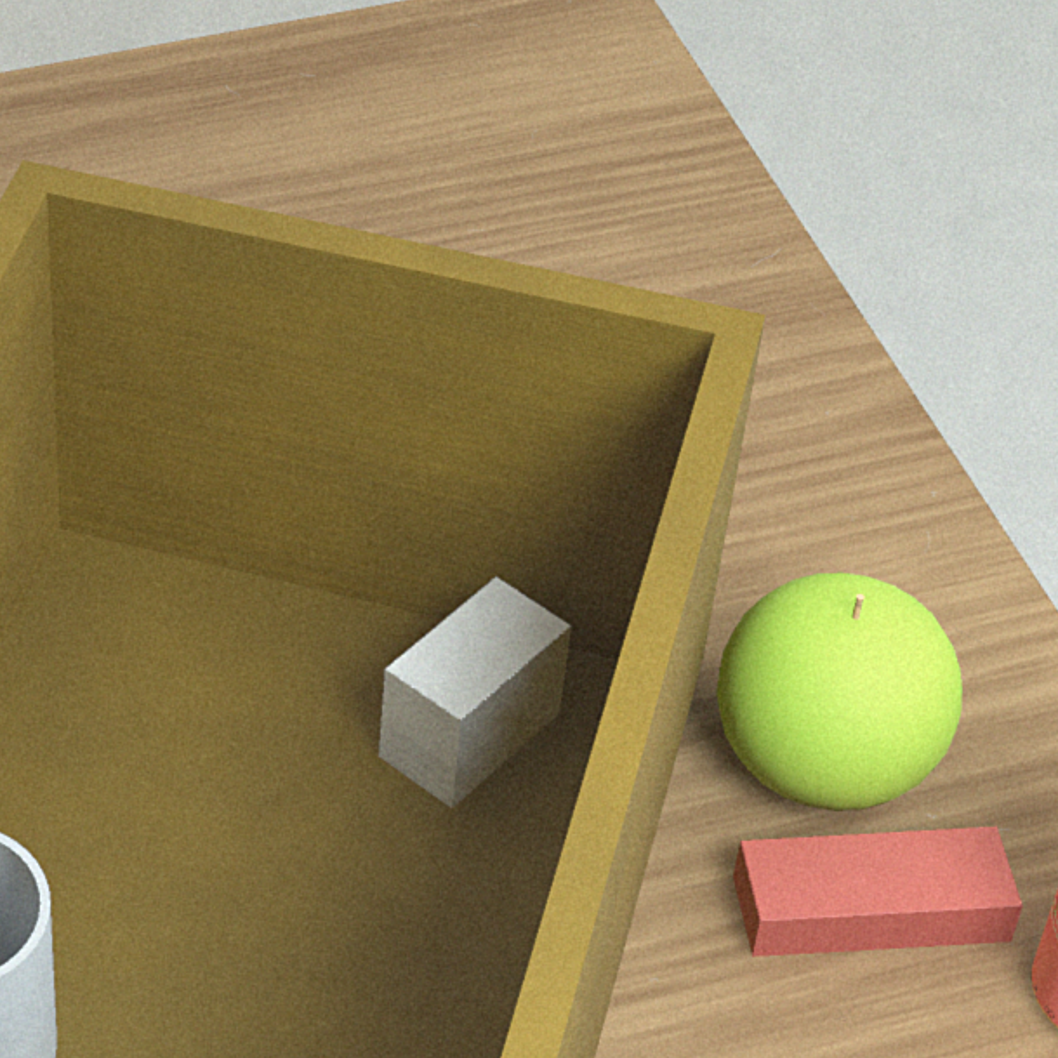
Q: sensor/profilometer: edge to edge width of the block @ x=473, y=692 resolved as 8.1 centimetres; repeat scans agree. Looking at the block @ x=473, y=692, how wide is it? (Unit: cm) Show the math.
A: Real size: about 8.1 cm (as stated)
There's nothing to calculate: the width is 8.1 cm.
